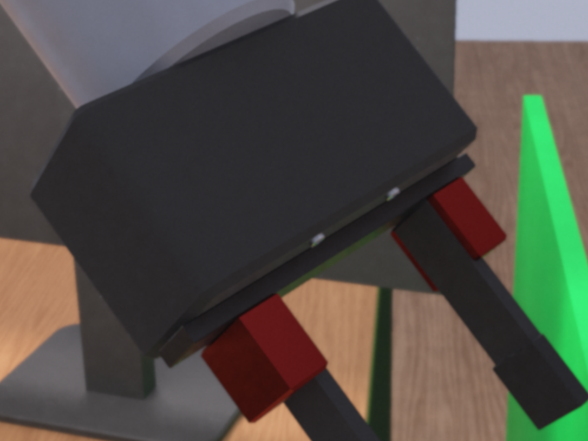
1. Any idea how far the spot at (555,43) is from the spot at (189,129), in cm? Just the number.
466
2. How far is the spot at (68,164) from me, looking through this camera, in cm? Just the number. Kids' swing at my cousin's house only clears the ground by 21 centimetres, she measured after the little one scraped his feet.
34
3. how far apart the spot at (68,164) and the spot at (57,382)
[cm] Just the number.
78
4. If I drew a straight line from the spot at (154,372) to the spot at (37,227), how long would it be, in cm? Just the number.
16
